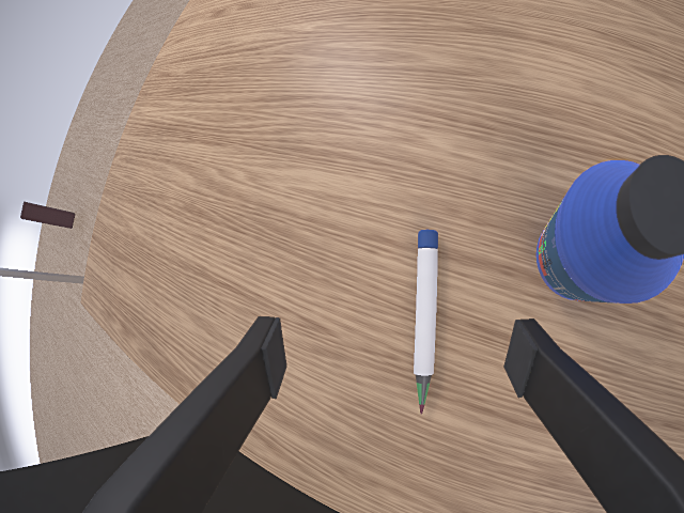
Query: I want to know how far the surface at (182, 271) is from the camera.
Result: Approx. 34.1 centimetres.
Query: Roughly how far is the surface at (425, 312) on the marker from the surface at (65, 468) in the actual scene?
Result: Approx. 71.8 centimetres.
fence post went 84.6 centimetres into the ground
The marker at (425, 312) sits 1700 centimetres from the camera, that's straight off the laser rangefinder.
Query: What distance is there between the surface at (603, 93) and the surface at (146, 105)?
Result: Approx. 55 centimetres.
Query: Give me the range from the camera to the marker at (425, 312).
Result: That 1700 centimetres doesn't fit this picture. I'd estimate 21.6 centimetres.
